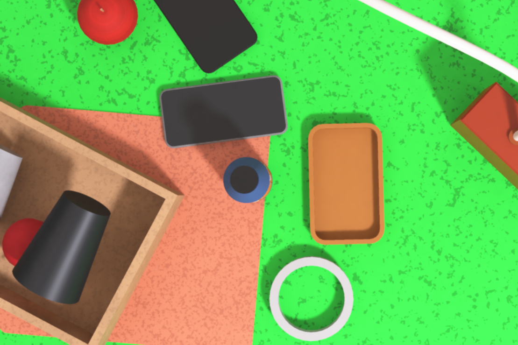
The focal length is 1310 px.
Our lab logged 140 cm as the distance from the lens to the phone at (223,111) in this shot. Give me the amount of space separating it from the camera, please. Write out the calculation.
Depth = 140.0 cm (from the question)
Answer: 140.0 cm
